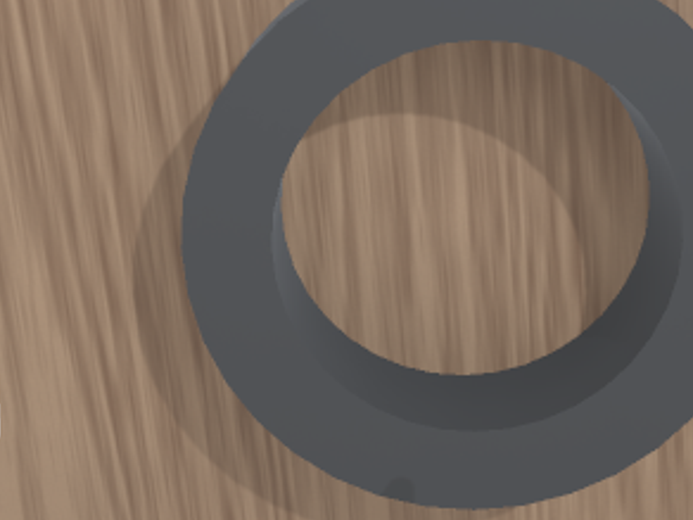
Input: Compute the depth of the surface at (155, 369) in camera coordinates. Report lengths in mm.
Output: 237
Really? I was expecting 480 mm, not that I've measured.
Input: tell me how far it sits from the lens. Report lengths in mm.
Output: 237
